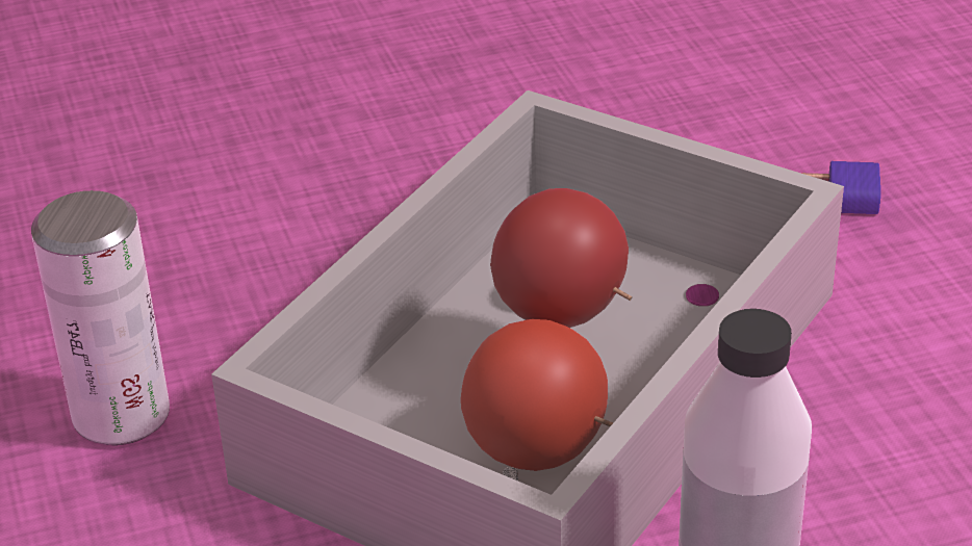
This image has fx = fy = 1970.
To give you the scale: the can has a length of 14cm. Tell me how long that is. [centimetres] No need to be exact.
14cm
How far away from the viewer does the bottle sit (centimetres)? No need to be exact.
85cm
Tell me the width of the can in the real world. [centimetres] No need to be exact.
5cm
